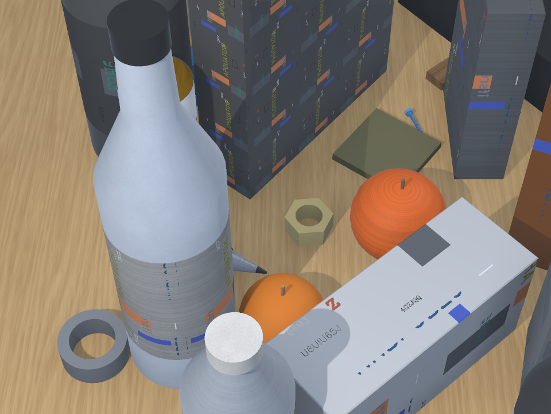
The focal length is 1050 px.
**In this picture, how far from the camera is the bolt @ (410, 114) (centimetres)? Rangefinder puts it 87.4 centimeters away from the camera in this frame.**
87.4 centimetres

